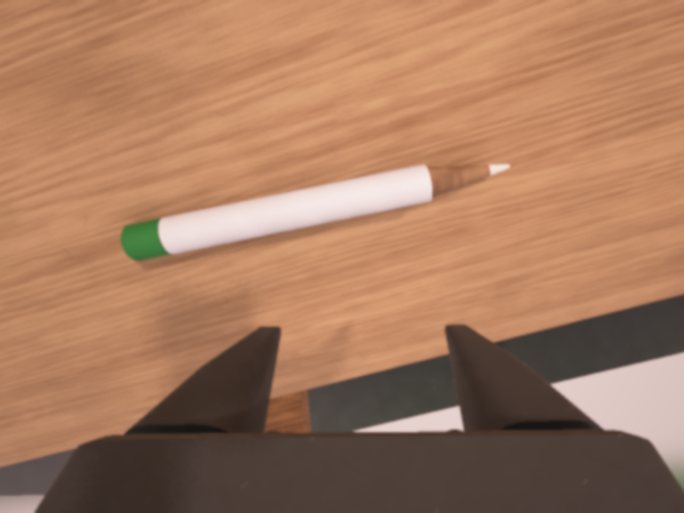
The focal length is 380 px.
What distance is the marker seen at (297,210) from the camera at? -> approx. 0.135 meters
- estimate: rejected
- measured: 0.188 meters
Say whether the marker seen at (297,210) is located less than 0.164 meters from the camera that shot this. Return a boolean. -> false
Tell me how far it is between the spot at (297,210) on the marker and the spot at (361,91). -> approx. 0.062 meters
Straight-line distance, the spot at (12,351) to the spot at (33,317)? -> approx. 0.061 meters
